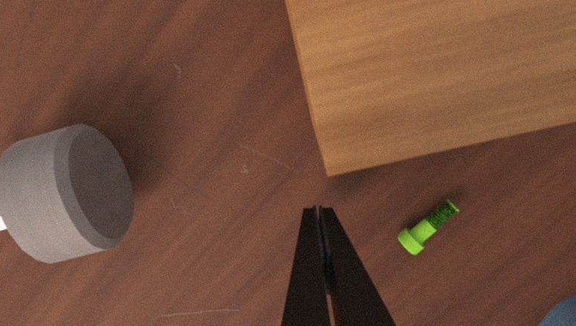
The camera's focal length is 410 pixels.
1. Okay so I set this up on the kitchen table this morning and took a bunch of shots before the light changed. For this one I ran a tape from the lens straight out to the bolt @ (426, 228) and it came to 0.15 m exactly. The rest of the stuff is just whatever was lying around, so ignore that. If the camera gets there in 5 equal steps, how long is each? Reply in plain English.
That would be 0.03 m.
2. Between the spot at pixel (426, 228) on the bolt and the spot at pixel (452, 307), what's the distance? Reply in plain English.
I get 0.046 m.
